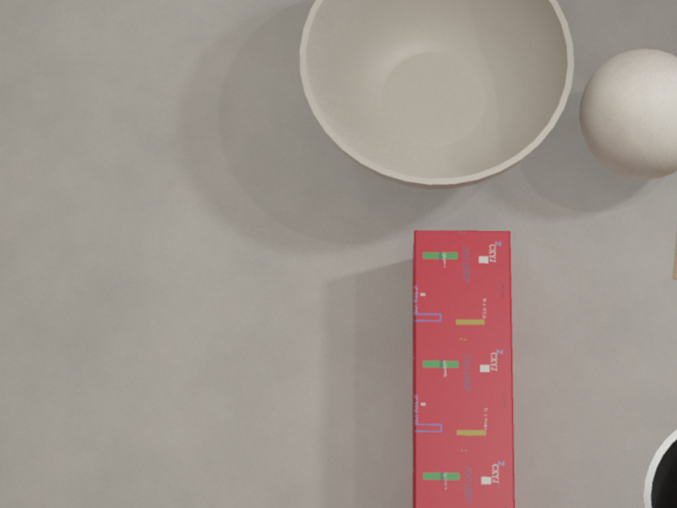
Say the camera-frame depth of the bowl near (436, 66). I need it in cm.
127.3 cm

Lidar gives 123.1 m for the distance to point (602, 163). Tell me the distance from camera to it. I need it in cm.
I think there's been a mix-up: it looks like 123.1 cm, not 123.1 m.

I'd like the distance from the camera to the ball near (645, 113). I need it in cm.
120.1 cm

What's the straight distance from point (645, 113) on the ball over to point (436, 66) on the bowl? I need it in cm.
12.2 cm

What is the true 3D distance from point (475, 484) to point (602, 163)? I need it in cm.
17.6 cm

